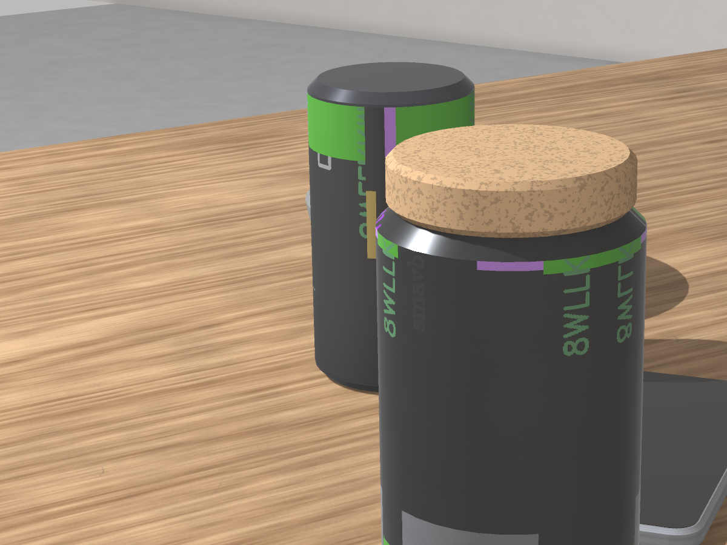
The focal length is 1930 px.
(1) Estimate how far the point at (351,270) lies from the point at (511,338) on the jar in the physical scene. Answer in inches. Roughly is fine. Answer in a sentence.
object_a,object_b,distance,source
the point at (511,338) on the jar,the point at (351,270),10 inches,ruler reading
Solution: A straight line from the point at (511,338) on the jar to the point at (351,270) would be 10 inches long.
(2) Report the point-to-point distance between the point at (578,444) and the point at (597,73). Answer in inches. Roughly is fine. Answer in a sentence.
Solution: Measured point to point, the point at (578,444) and the point at (597,73) are 34 inches apart.
